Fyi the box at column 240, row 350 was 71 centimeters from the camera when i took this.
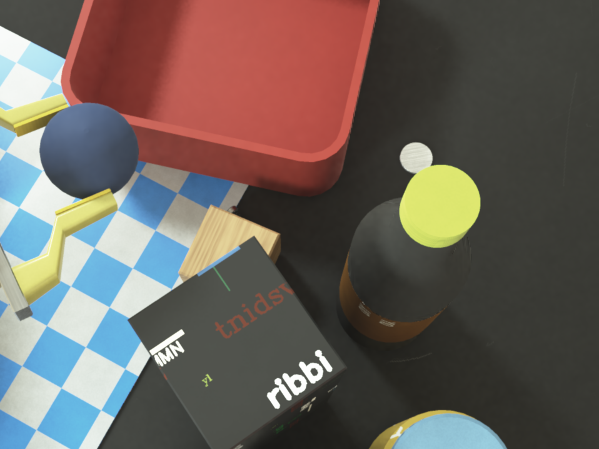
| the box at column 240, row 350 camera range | 71 centimeters |
